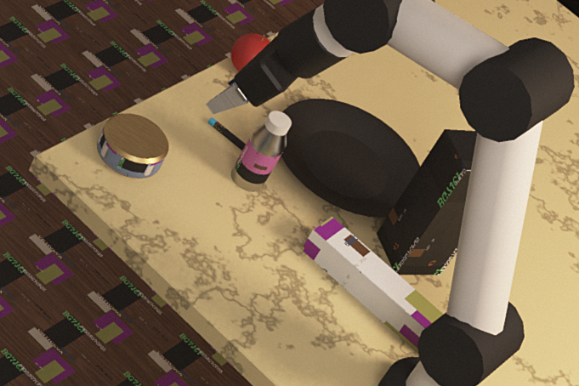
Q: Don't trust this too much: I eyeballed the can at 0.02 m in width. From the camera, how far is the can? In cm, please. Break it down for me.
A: Real span ≈ 8.3 cm
Endpoints: (102, 131), (163, 161)
Apparent span = √((163 − 102)² + (161 − 131)²) = 68 px
Focal length ≈ 1650 px
Depth = focal length × real span ÷ apparent span = 1650 × 8.3 ÷ 68 = 201.4 cm
